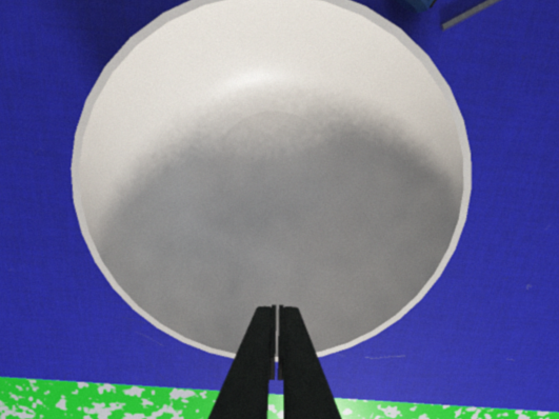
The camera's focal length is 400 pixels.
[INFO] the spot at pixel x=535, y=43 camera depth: 20 cm.
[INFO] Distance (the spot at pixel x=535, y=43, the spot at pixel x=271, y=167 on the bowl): 14 cm.
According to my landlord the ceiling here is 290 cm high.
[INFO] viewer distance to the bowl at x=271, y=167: 21 cm.
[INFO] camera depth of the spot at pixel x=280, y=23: 16 cm.
